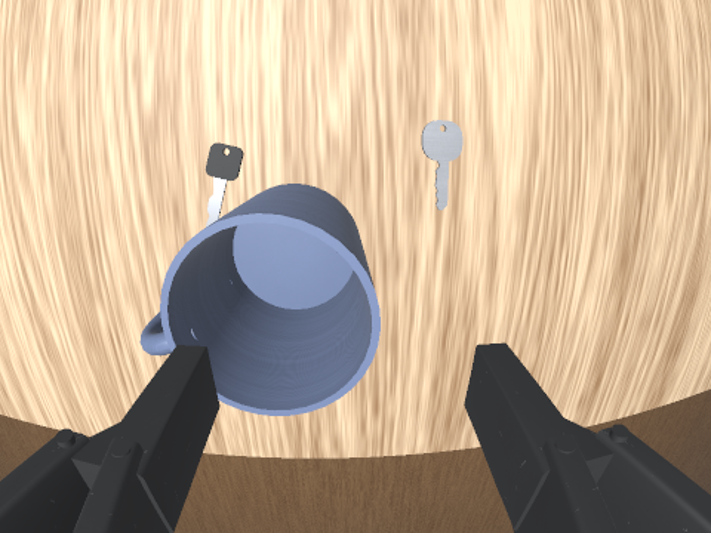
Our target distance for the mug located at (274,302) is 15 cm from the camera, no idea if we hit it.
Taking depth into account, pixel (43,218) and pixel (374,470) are 144 cm apart.
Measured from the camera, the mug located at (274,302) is 23 cm away.
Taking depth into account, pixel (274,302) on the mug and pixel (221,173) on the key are 8 cm apart.
